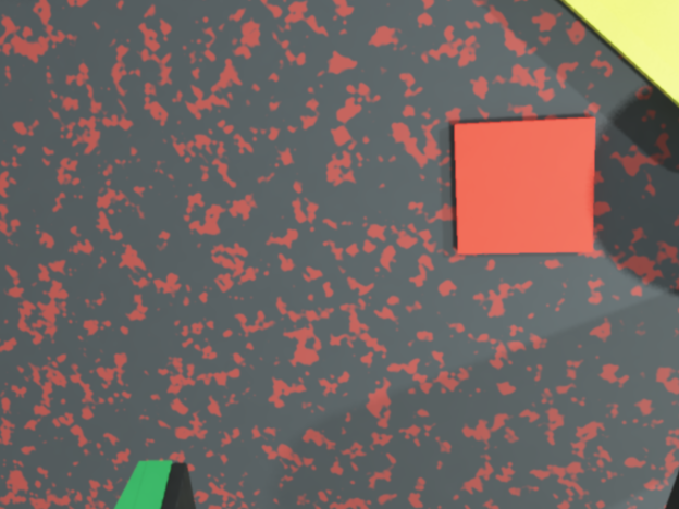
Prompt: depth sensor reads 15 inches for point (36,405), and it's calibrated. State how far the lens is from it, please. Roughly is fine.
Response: Depth: 15 inches.

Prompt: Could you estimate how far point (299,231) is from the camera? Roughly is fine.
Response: The depth is 13 inches.

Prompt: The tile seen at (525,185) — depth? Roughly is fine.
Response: 12 inches from the camera.

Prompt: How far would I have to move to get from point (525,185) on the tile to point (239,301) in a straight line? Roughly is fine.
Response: Straight line: 5 inches.

